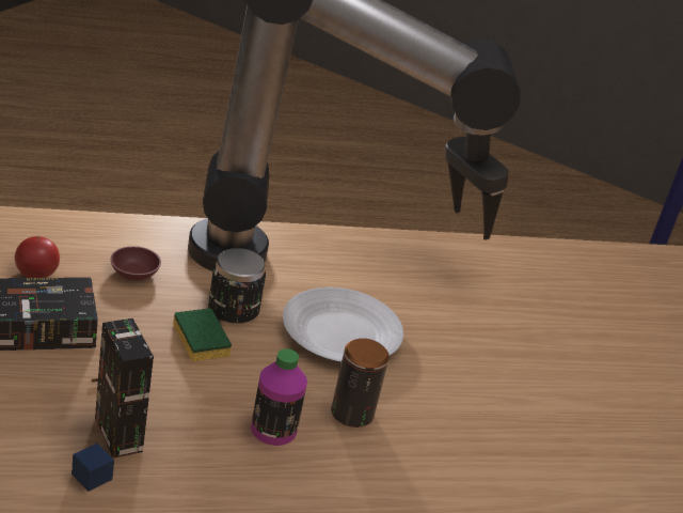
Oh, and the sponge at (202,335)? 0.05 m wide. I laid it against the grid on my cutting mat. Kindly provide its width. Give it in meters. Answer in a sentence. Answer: The physical width of the sponge at (202,335) comes out to 0.05 m.
